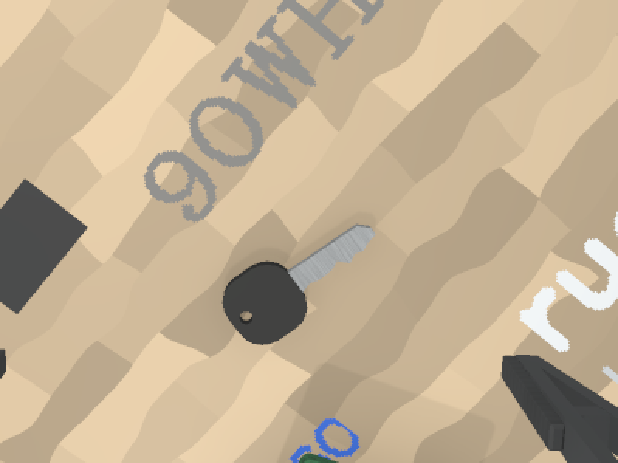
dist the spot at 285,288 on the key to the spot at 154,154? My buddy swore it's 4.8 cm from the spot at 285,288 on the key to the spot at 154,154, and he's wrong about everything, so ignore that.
5.6 cm.
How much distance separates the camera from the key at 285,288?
24.9 cm.
